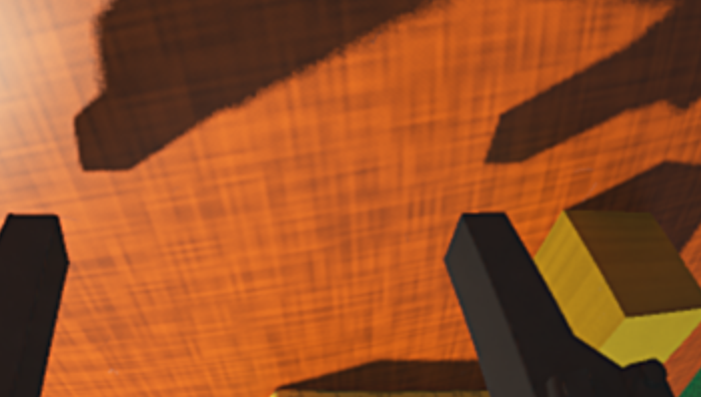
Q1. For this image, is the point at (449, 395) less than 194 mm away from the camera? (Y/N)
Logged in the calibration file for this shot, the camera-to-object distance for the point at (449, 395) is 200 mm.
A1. N.

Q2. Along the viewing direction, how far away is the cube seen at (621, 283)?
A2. ~133 mm.

